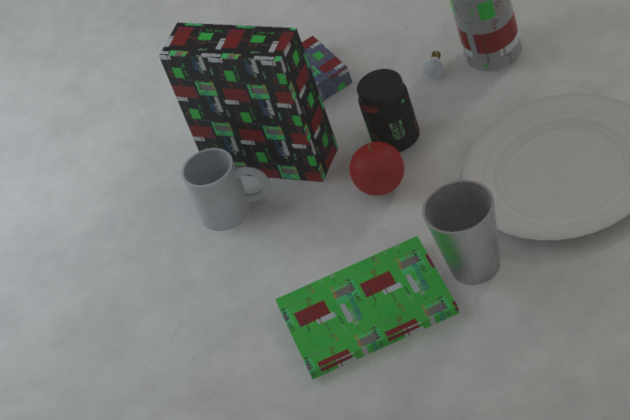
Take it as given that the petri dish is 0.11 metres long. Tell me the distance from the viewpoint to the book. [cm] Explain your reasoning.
Real size ≈ 18.2 cm
Opposite edges: (294, 339), (438, 274)
Size in pixels = √((438 - 294)² + (339 - 274)²) = 158 px
Focal length ≈ 1900 px
Distance from the camera = focal length × real size / size in pixels = 1900 × 18.2 / 158 = 218.9 cm
